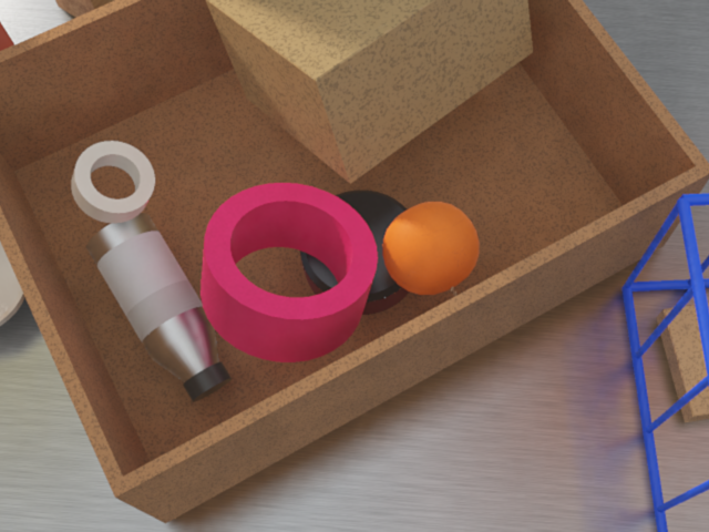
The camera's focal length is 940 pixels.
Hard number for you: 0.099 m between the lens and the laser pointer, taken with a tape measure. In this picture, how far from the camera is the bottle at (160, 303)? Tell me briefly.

Roughly 0.625 m.

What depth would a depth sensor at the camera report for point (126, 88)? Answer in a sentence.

I'd say 0.706 m.

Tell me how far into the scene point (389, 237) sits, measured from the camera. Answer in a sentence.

I'd say 0.605 m.

